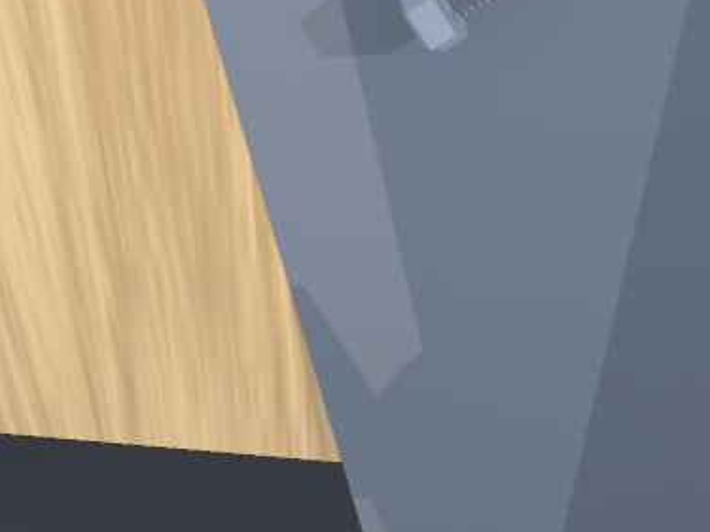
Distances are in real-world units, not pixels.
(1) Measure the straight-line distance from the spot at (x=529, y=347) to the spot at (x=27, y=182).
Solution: Around 5.4 inches.
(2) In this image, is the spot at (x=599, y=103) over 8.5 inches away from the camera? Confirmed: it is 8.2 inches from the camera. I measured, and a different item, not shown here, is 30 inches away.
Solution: No.
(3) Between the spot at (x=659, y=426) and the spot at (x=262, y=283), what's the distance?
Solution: Around 4.3 inches.
